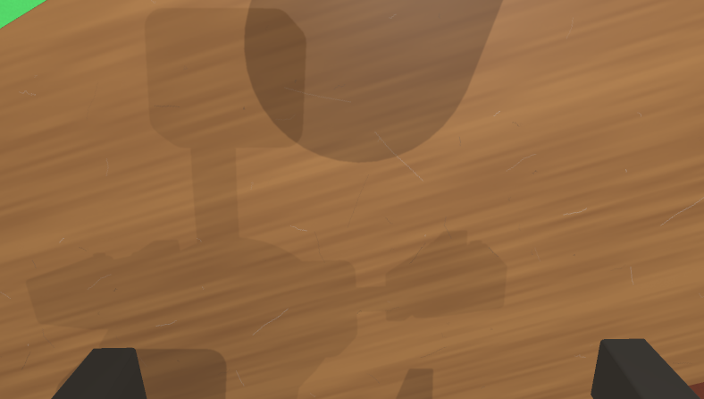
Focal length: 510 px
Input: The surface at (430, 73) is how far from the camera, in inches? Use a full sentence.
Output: The distance from the camera to the surface at (430, 73) is 7.2 inches.
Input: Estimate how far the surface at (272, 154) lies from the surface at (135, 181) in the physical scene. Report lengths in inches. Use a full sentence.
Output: The 3D distance between the surface at (135, 181) and the surface at (272, 154) comes to 2.1 inches.
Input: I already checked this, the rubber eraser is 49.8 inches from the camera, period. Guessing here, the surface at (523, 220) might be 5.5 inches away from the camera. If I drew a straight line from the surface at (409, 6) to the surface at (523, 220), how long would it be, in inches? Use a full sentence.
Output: A straight line from the surface at (409, 6) to the surface at (523, 220) would be 3.7 inches long.
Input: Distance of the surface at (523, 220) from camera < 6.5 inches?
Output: no
